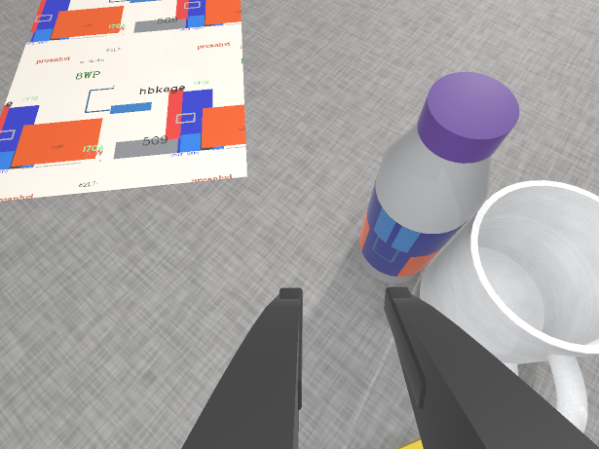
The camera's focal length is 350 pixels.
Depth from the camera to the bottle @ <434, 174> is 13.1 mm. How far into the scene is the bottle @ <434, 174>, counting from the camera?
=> Roughly 13.1 cm. The 13.1 mm figure must have the wrong number or unit.
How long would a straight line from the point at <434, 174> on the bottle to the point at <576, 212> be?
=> 9.6 cm.
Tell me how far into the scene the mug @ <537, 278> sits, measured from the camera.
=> 21.9 cm.
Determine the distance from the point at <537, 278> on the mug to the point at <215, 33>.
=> 34.1 cm.
